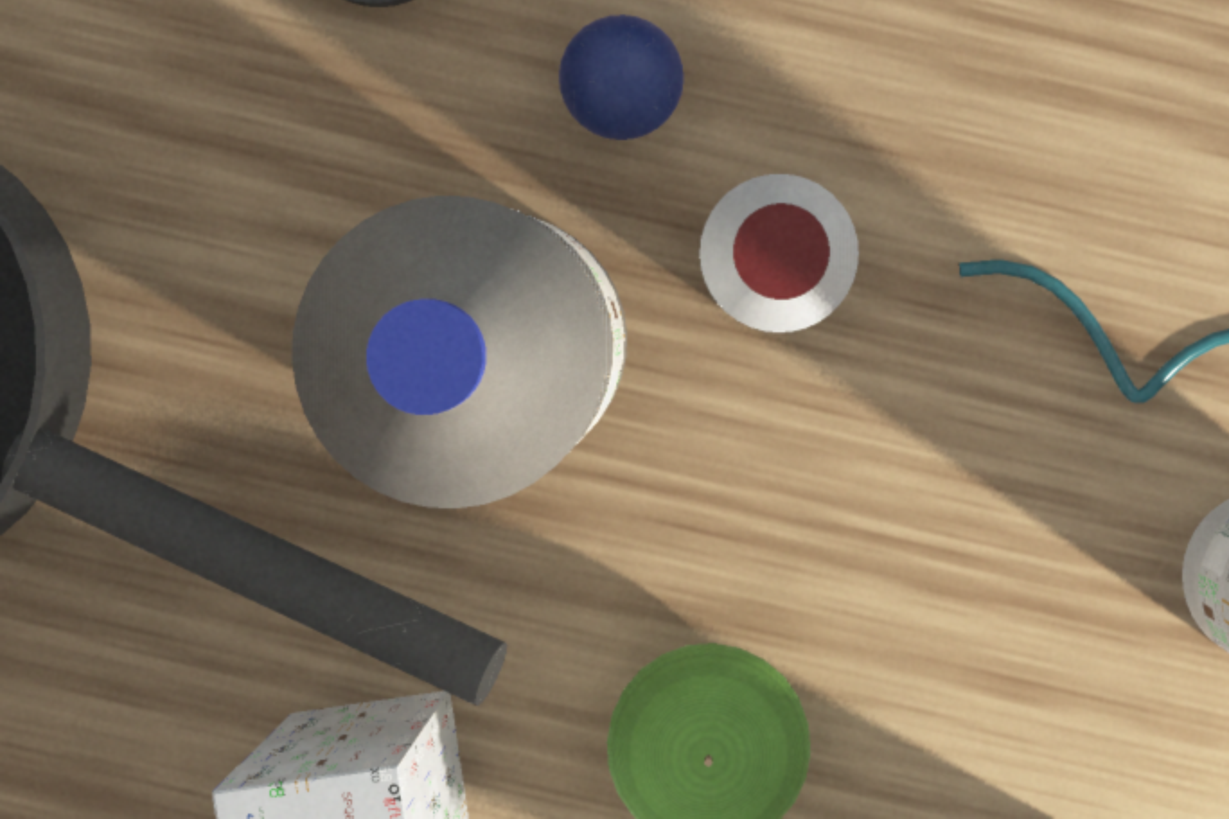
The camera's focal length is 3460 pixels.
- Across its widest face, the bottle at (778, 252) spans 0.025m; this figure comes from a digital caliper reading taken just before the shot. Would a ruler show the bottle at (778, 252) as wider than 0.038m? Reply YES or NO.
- NO
